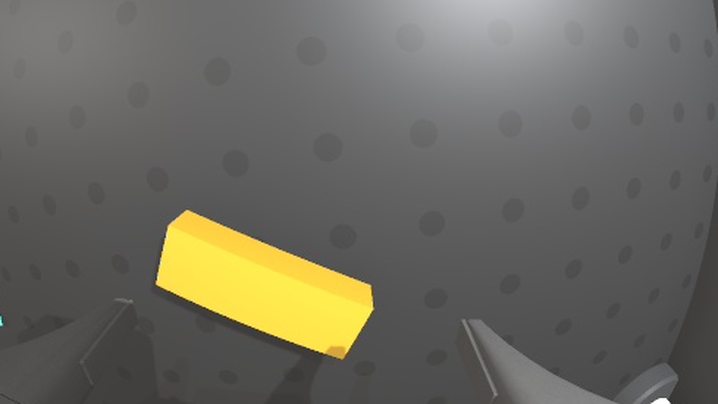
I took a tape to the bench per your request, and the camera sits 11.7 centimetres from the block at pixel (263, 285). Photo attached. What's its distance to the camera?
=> 11.7 centimetres
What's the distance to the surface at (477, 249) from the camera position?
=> approximately 13.4 centimetres
